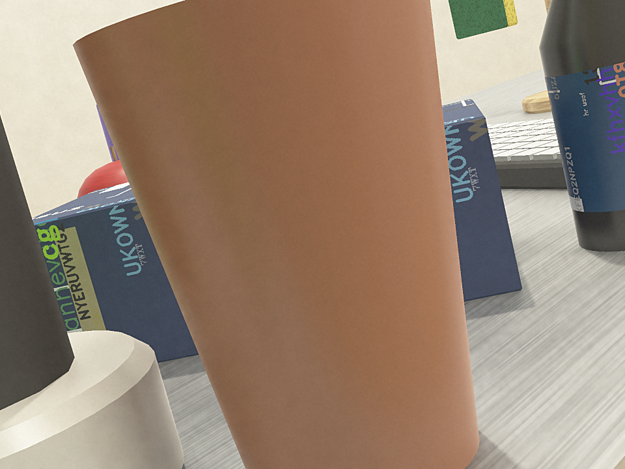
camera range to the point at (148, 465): 200 millimetres
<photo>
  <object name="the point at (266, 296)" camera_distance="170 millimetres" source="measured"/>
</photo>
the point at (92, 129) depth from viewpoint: 3179 millimetres
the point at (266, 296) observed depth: 170 millimetres
